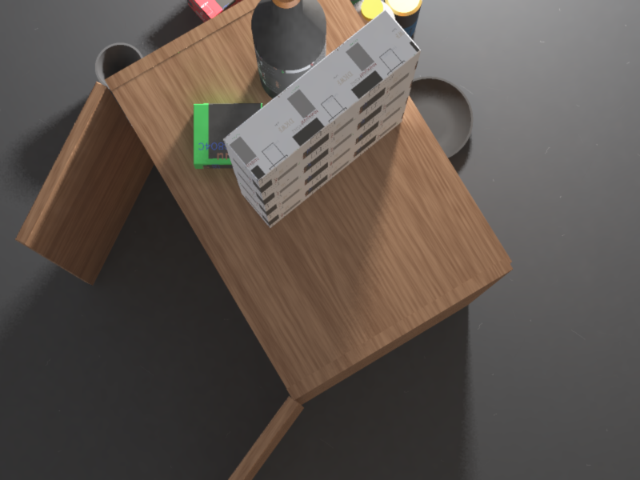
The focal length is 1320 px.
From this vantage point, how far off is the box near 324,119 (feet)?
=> 4 feet
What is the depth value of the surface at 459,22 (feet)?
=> 6.5 feet
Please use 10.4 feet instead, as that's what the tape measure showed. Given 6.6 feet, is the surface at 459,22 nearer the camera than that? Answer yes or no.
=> No
